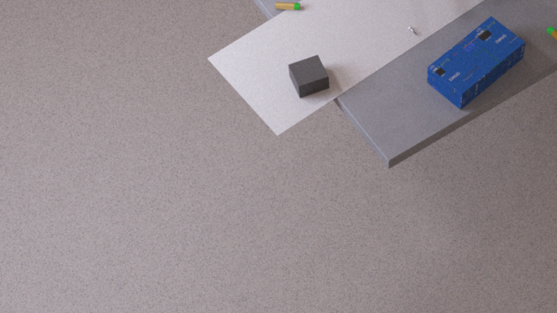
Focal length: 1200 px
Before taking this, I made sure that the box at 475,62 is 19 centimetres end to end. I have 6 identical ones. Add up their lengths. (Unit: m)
1.14 m

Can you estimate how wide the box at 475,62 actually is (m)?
0.1 m

